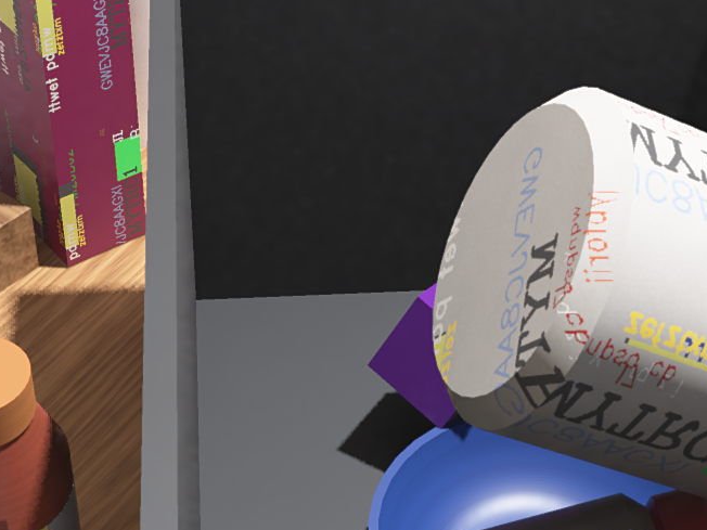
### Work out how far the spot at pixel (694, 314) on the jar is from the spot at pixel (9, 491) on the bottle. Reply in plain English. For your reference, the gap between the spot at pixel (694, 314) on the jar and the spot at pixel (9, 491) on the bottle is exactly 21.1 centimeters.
21.1 centimeters, as you mentioned.

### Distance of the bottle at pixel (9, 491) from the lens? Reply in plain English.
46 centimeters from the camera.

